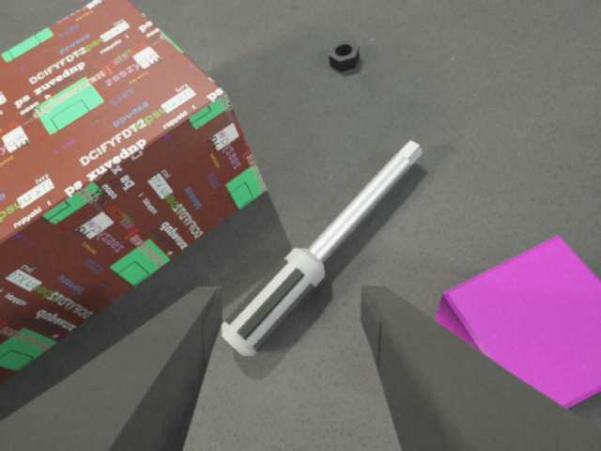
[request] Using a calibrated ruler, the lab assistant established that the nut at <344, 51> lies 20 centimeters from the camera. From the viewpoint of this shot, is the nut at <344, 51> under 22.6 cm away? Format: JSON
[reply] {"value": true}
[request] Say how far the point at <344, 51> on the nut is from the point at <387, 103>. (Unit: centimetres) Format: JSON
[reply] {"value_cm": 3.6}
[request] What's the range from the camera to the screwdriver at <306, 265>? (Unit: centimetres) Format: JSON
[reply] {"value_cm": 13.9}
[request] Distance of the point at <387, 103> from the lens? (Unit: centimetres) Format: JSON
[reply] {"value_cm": 18.4}
